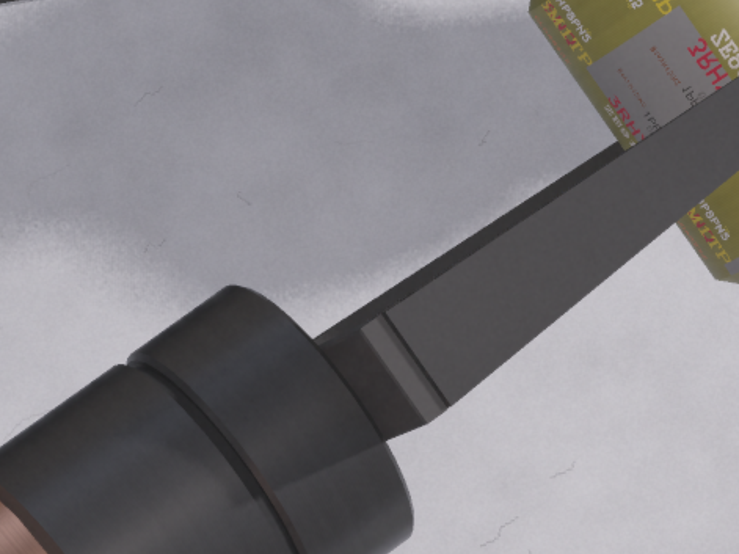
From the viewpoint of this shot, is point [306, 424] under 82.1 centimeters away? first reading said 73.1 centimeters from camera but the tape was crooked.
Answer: no
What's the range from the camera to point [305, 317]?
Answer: In camera coordinates, point [305, 317] has a depth of 131.7 centimeters.
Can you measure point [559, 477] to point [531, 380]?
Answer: A string stretched from point [559, 477] to point [531, 380] would measure 2.7 centimeters.
